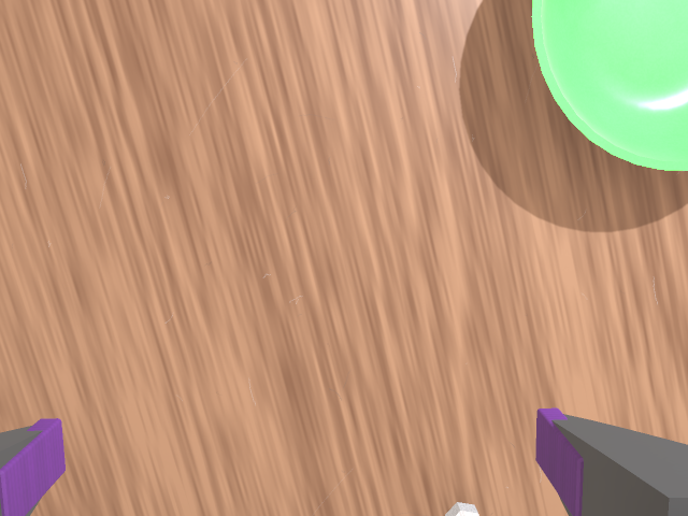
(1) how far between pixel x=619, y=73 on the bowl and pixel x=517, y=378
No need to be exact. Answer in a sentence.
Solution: The segment joining pixel x=619, y=73 on the bowl and pixel x=517, y=378 has a length of 12cm.
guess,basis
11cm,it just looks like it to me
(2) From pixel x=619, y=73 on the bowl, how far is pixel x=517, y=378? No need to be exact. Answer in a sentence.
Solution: From pixel x=619, y=73 on the bowl to pixel x=517, y=378 it is 12cm.
